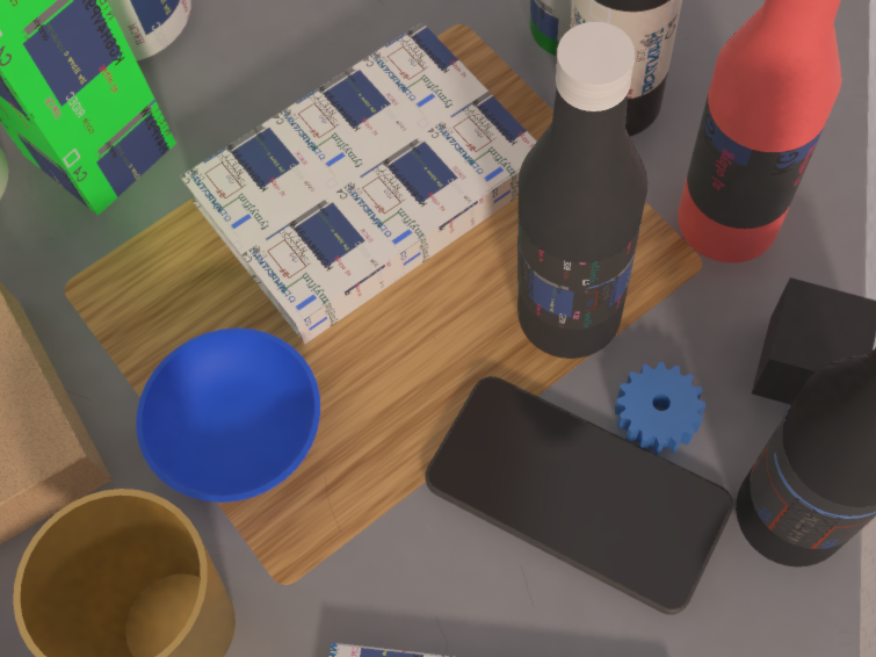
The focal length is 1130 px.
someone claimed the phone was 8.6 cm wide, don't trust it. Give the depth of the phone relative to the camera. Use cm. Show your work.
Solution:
Physical size ≈ 7.4 cm
Edge pixels: (549, 553), (609, 432)
Size in the image = √((609 - 549)² + (553 - 432)²) = 135 px
Depth = focal length × physical size / size in the image = 1130 × 7.4 / 135 = 61.9 cm
